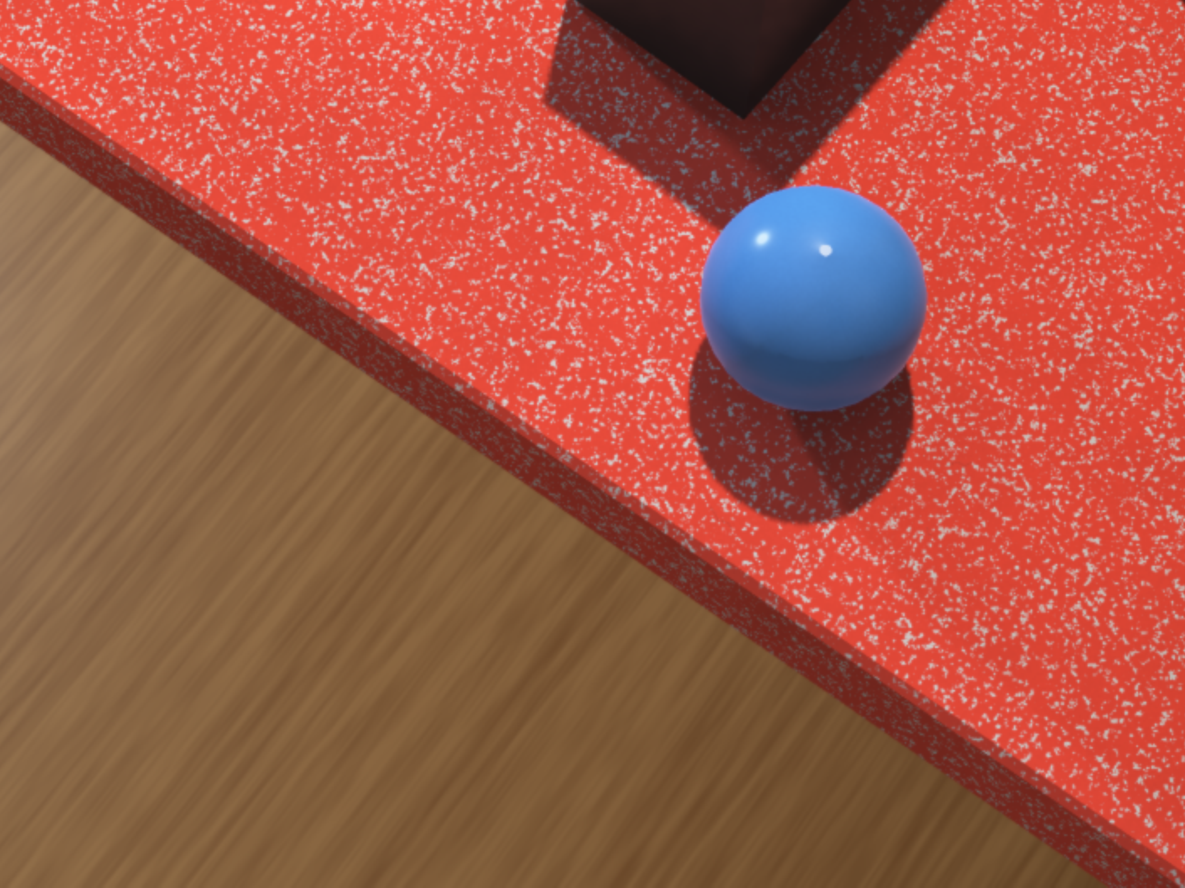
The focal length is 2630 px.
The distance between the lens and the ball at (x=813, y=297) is 47.7 cm.
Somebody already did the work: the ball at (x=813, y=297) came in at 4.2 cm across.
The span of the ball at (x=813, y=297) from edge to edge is 4.2 cm.
